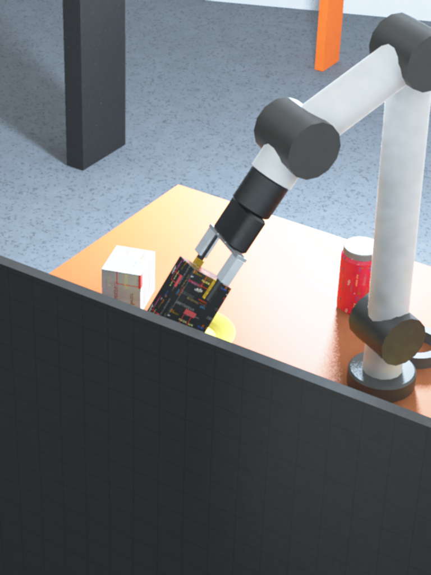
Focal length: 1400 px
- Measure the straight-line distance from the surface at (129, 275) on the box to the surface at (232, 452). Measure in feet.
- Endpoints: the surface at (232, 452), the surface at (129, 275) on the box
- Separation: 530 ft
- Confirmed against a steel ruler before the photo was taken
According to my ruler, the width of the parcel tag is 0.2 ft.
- That 530 ft doesn't fit this picture. I'd estimate 2 ft.
